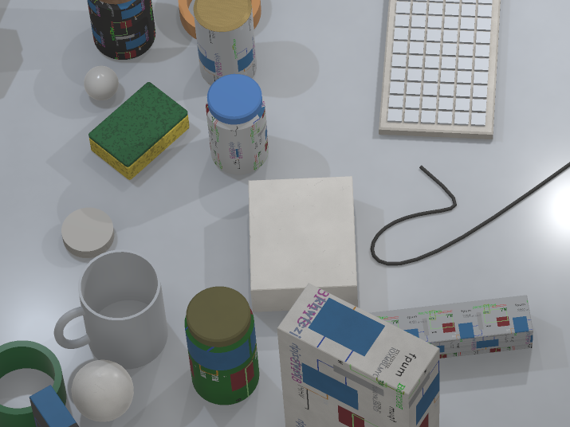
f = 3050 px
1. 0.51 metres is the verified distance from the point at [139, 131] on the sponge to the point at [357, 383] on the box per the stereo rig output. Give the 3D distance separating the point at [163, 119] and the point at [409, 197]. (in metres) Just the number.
0.29
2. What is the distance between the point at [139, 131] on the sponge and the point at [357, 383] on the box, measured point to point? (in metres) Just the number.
0.51
